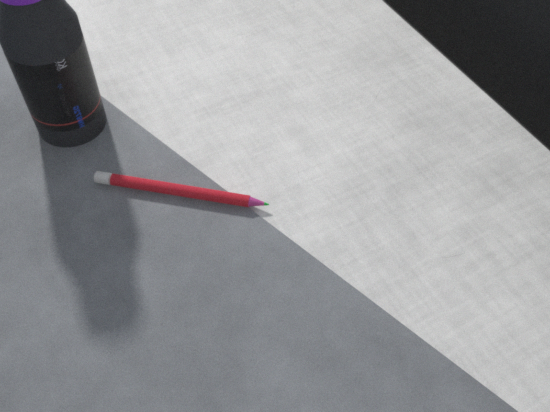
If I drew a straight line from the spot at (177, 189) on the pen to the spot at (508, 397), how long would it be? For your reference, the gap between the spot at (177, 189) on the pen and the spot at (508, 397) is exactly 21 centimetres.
21 centimetres
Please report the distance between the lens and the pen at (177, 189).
34 centimetres
